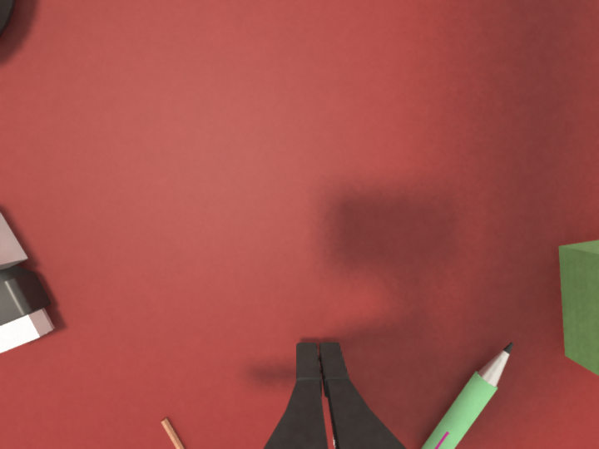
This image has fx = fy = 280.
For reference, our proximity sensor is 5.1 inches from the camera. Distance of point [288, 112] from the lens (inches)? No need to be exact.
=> About 5 inches
